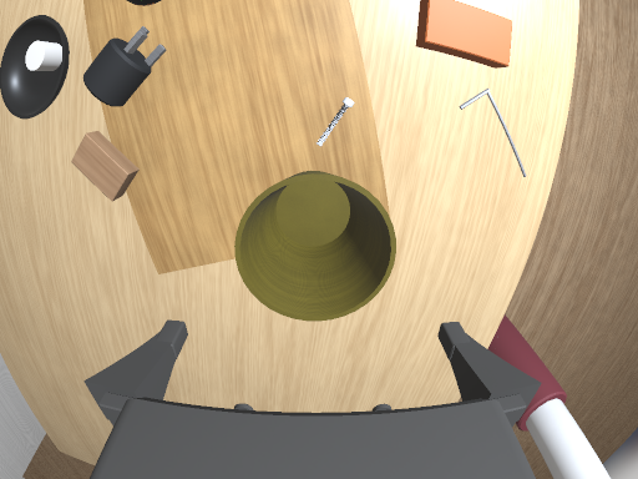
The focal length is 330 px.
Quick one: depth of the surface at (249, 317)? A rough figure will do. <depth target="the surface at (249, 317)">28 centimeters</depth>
28 centimeters
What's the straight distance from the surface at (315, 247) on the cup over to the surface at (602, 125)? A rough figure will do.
134 centimeters
